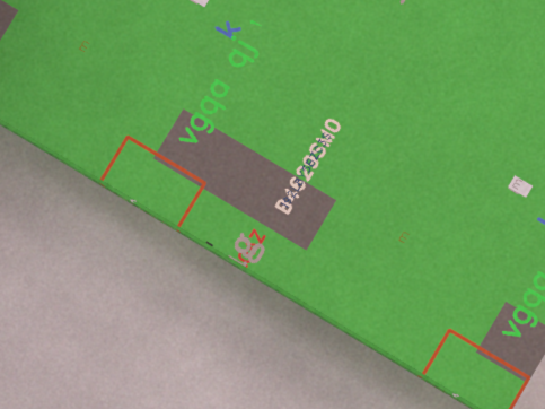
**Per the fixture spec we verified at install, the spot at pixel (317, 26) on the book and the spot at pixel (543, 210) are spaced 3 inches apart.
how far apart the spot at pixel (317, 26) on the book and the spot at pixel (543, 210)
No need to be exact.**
I get 3 inches.

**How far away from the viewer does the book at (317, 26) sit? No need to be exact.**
The camera is 24 inches from the book at (317, 26).

